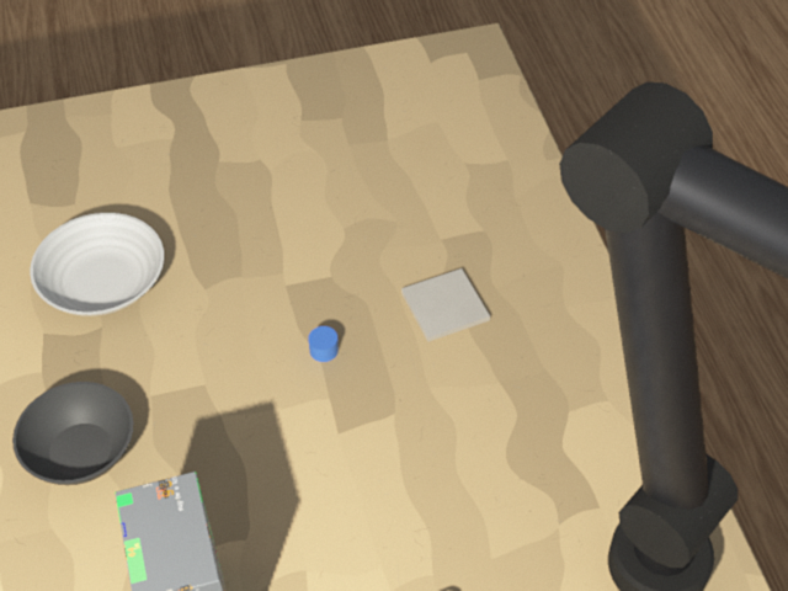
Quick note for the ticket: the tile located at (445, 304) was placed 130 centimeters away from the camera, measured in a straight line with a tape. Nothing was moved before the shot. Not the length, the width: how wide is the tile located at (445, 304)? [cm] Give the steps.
Distance from the camera ≈ 130.0 cm (given)
Edge pixels: (414, 315), (476, 293)
Apparent size = √((476 - 414)² + (315 - 293)²) = 66 px
Focal length ≈ 1230 px
Real size = distance from the camera · apparent size / focal length = 130.0 · 66 / 1230 = 7.0 cm
